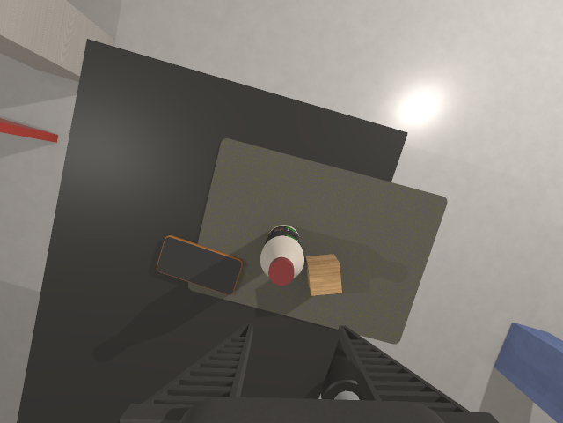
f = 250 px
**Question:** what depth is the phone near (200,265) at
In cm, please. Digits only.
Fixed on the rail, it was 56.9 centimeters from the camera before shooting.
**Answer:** 56.9

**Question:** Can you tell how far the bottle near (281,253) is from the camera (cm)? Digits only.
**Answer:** 39.1

